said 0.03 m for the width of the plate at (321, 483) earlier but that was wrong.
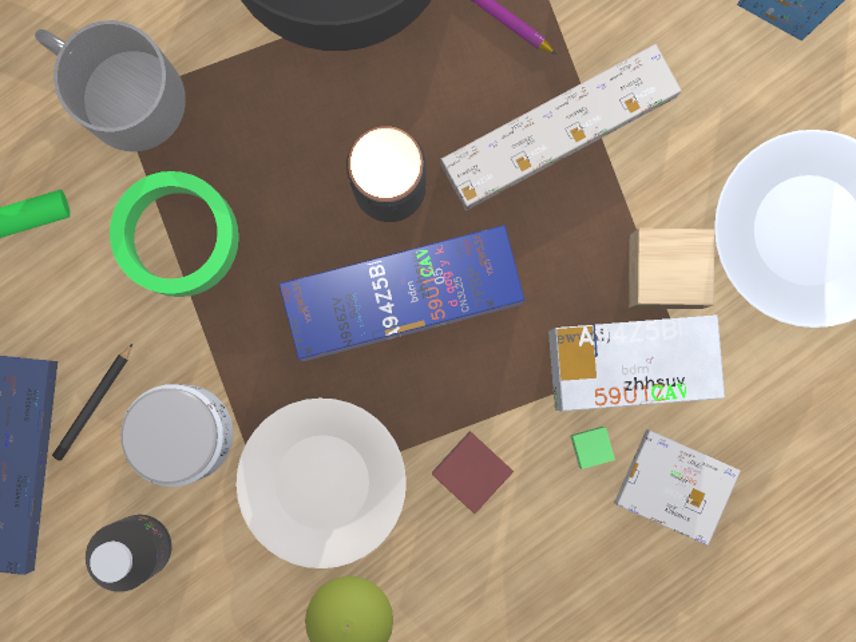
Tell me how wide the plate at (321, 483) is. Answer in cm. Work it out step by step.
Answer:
Depth ~ 140.3 cm
Endpoints: (237, 483), (405, 483)
Apparent span = 405 - 237 = 168 px
Focal length ~ 1690 px
True span = depth * apparent span / focal length = 140.3 * 168 / 1690 = 13.9 cm
